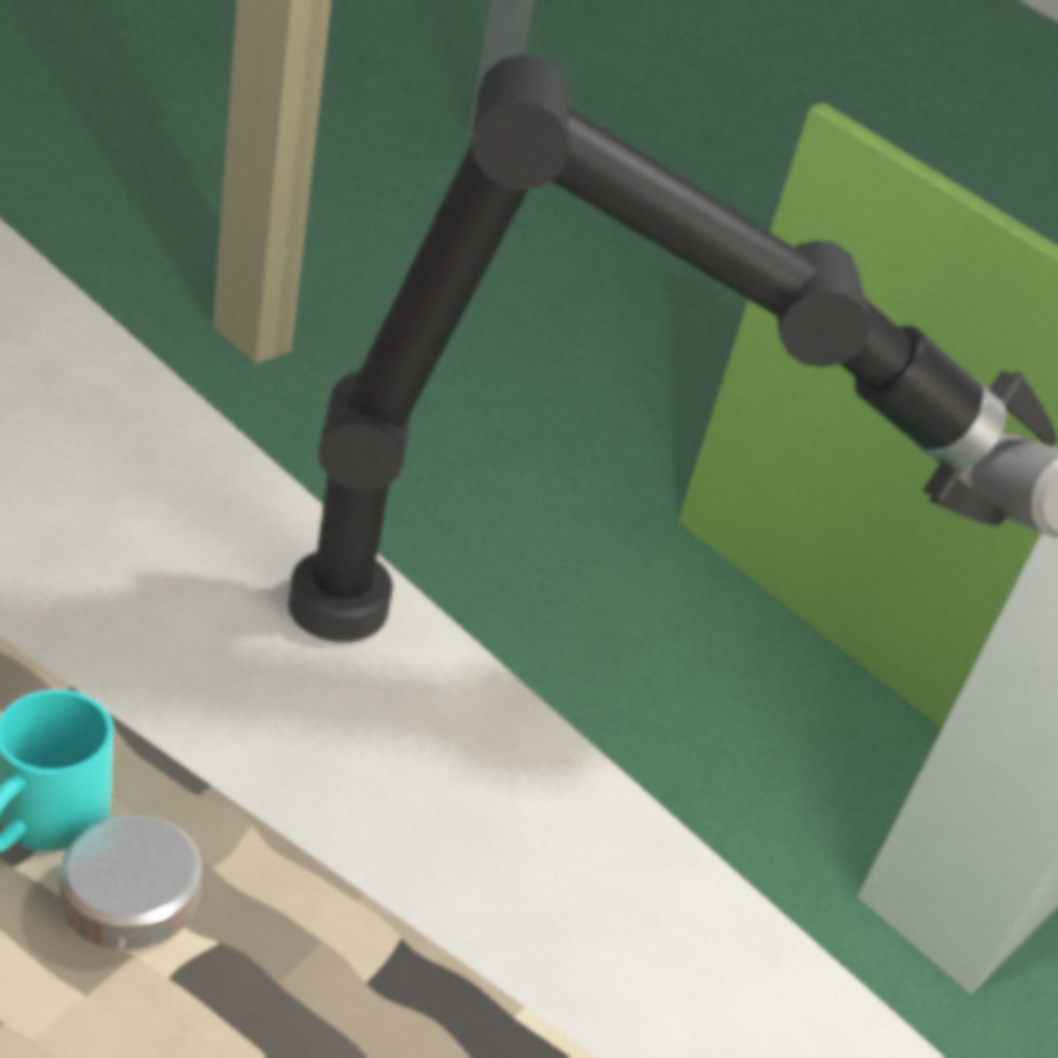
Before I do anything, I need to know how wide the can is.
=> Roughly 8.2 centimeters.
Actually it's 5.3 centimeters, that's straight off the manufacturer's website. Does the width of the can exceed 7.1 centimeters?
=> Nope
